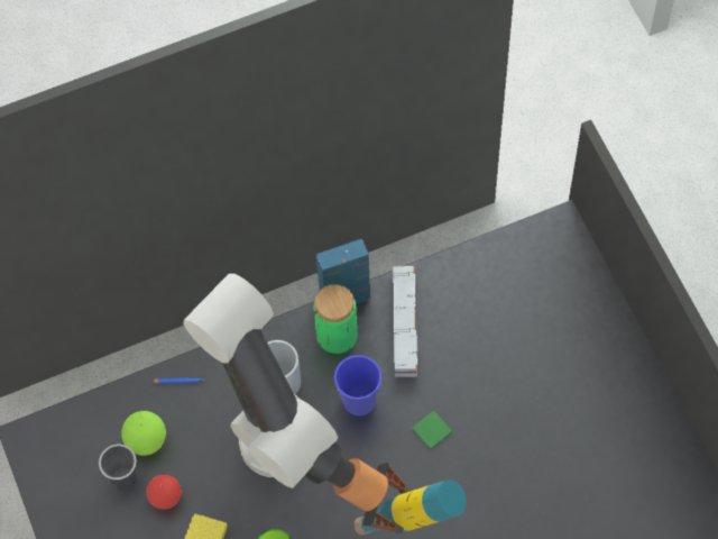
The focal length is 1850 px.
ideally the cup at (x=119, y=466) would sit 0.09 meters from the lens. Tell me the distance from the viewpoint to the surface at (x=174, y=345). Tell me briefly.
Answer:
The surface at (x=174, y=345) is at a depth of 4.1 meters.
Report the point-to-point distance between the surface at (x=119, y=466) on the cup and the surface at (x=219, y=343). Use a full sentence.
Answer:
Between the surface at (x=119, y=466) on the cup and the surface at (x=219, y=343), the distance is 0.55 meters.
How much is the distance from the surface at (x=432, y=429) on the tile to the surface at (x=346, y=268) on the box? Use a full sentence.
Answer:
A string stretched from the surface at (x=432, y=429) on the tile to the surface at (x=346, y=268) on the box would measure 0.33 meters.
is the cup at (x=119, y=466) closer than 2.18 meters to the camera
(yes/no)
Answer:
no
